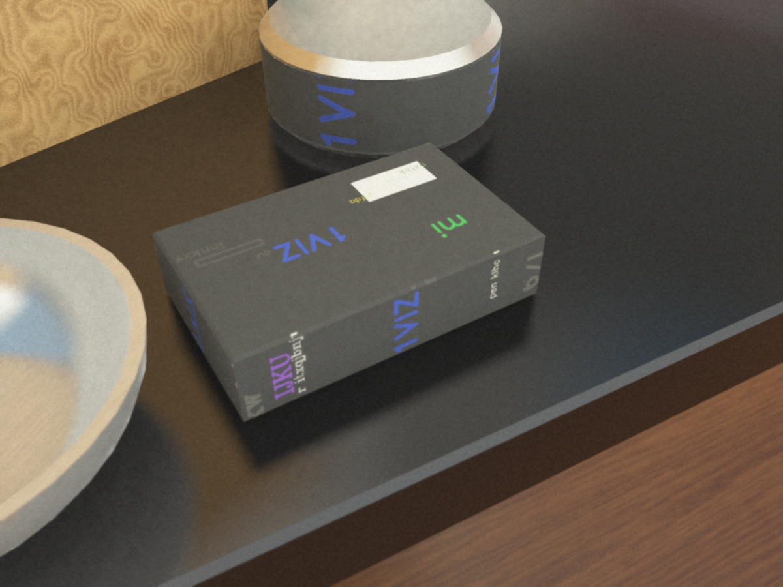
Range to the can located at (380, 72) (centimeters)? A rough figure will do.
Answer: 24 centimetres.
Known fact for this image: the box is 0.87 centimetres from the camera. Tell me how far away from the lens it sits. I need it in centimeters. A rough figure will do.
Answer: It looks closer to 19 centimetres, so I'd double-check that 0.87 centimetres.
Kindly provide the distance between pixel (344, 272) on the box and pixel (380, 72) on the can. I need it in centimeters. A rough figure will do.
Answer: 8 centimetres.
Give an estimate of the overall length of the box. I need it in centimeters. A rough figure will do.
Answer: 9 centimetres.
